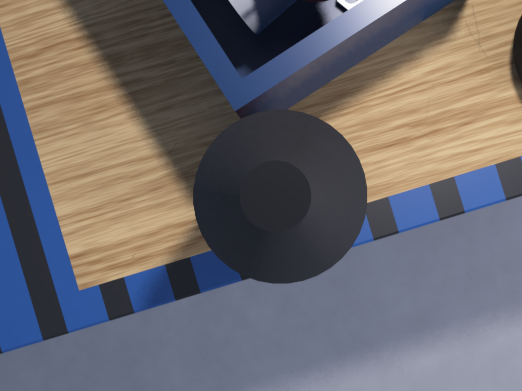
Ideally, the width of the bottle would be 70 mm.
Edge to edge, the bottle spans 86 mm.
